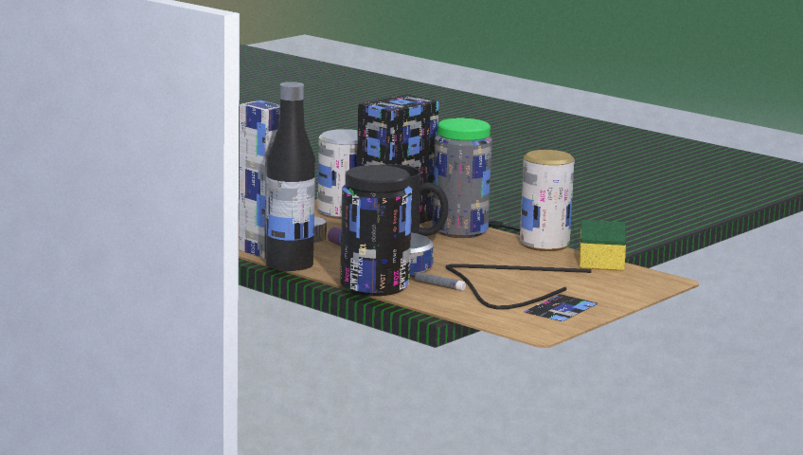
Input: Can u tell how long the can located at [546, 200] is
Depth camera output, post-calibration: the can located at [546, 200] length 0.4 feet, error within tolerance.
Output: 0.4 feet
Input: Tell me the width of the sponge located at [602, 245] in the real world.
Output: about 0.2 feet
